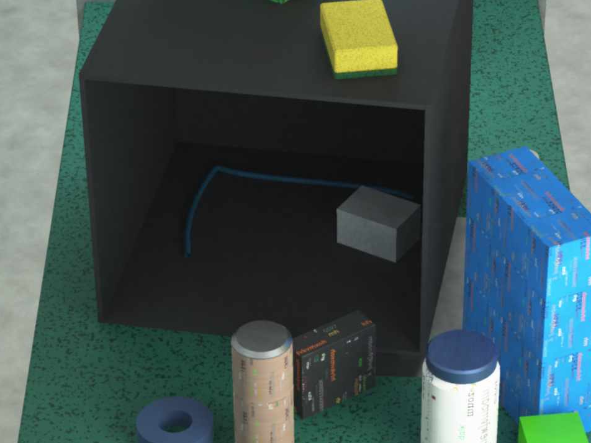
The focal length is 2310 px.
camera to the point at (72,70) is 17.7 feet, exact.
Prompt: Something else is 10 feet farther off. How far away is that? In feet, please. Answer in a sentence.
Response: That would be 27.7 feet.

